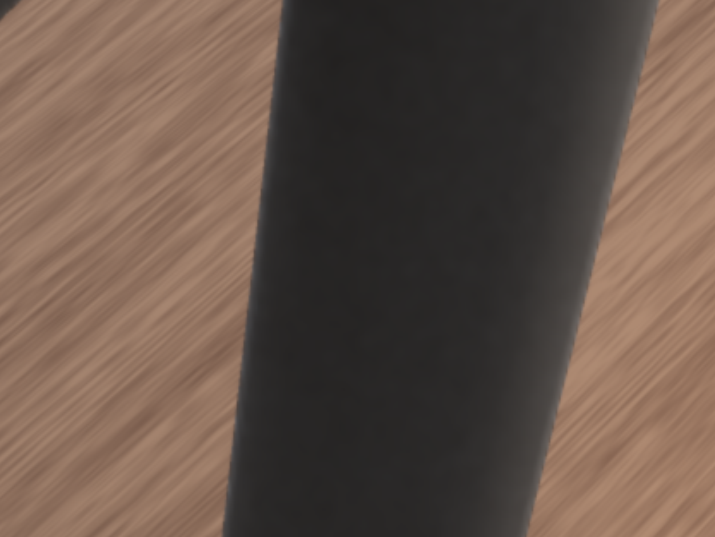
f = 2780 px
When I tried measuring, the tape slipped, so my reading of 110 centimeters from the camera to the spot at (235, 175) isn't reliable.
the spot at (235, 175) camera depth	110.5 centimeters.
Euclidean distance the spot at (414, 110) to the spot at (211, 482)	58.6 centimeters.
